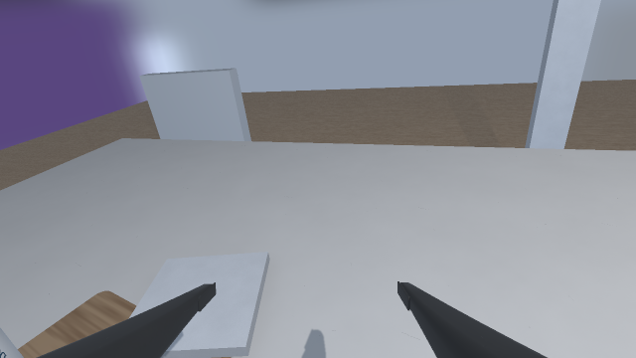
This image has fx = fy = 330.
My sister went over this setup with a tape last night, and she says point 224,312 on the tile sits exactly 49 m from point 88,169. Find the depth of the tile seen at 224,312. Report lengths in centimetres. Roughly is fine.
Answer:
Approximately 25 centimeters.
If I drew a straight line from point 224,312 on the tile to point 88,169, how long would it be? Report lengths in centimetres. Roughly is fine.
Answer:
That 49 m doesn't fit this picture. I'd estimate 49 centimeters.
